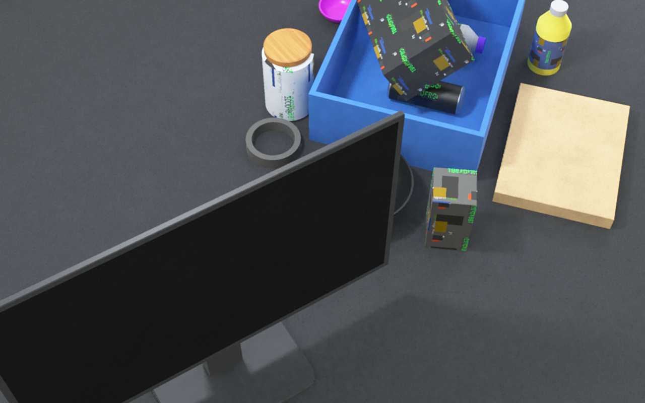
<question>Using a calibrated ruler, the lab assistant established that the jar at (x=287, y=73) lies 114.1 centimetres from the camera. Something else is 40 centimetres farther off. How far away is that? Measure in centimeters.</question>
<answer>That comes to 154.1 centimetres.</answer>
